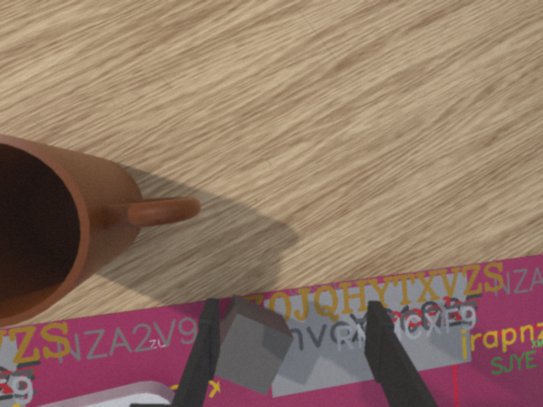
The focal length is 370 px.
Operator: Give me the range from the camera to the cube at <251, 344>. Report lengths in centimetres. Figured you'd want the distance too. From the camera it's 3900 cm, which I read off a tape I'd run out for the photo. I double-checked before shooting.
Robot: 3900 cm can't be right. It looks like about 20.4 cm.
